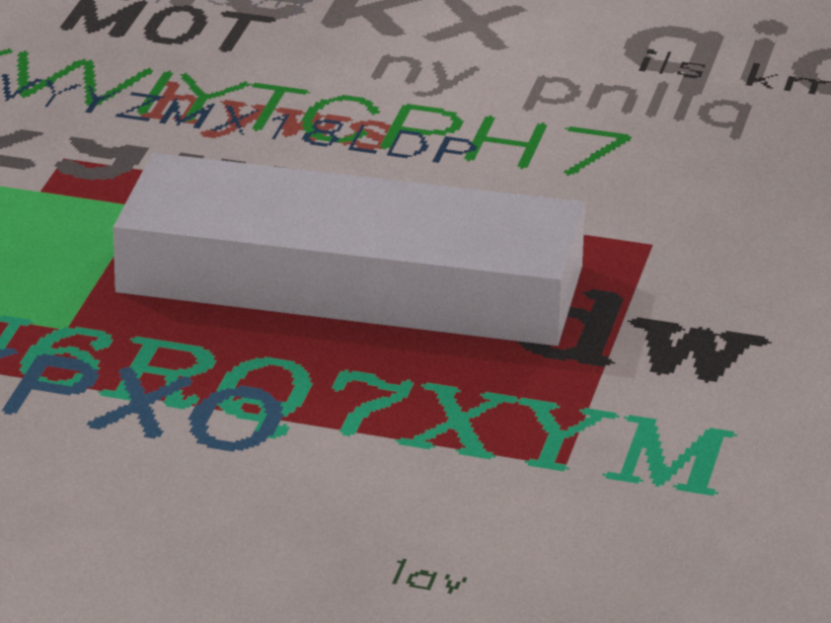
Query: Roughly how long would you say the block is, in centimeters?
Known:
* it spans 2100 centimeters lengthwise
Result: Roughly 9 centimeters. The 2100 centimeters figure must have the wrong number or unit.
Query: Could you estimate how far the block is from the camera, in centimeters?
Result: It's about 65.7 centimeters away.
